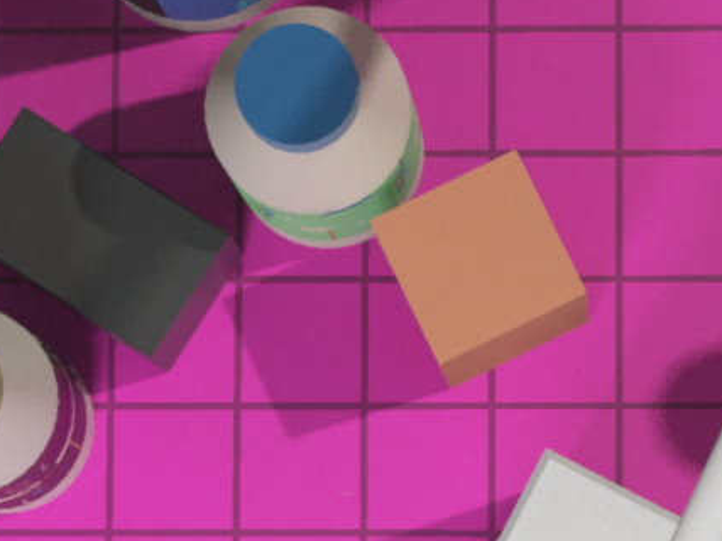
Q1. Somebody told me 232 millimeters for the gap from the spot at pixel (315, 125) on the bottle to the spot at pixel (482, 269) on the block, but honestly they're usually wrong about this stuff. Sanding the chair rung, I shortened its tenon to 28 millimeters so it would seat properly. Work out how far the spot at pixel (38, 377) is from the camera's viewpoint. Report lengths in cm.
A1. Seen from the camera, the spot at pixel (38, 377) lies at a depth of 97.6 cm.

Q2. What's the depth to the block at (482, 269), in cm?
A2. The depth of the block at (482, 269) is 99.3 cm.

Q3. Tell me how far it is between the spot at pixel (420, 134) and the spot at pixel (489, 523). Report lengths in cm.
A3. Measured in 3D, the distance from the spot at pixel (420, 134) to the spot at pixel (489, 523) is 10.5 cm.

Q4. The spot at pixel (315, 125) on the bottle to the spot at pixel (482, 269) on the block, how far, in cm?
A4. The straight-line distance between the spot at pixel (315, 125) on the bottle and the spot at pixel (482, 269) on the block is 6.6 cm.

